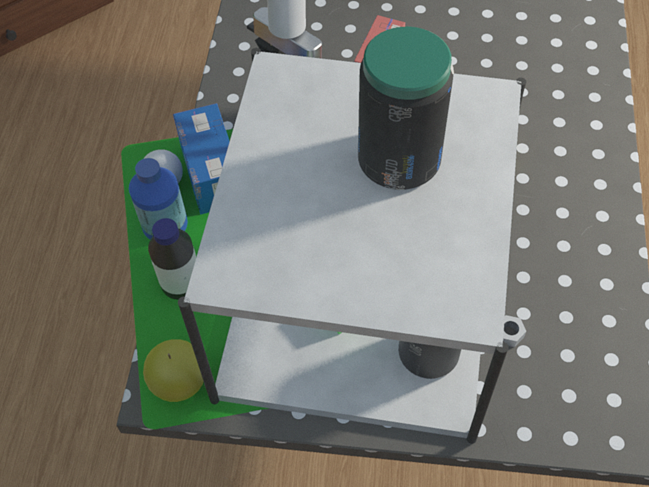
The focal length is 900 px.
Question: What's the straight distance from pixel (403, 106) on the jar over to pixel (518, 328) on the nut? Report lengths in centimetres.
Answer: 40.2 centimetres

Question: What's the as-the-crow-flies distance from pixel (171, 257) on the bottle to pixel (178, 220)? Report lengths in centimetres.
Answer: 11.4 centimetres

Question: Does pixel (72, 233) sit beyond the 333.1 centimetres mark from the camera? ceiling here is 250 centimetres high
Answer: no

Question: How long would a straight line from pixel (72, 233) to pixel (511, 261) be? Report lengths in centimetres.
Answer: 125.5 centimetres

